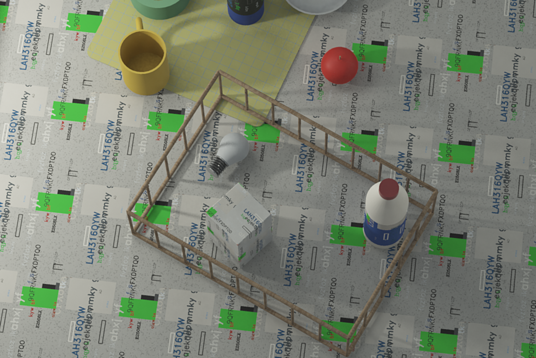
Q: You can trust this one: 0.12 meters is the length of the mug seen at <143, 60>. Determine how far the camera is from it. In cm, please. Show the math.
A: Physical span = 12.0 cm (from the question)
Edges: (135, 22), (151, 94)
Apparent span = sqrt((151 - 135)^2 + (94 - 22)^2) = 74 px
Focal length: about 2010 px
Depth = focal length * physical span / apparent span = 2010 * 12.0 / 74 = 325.9 cm
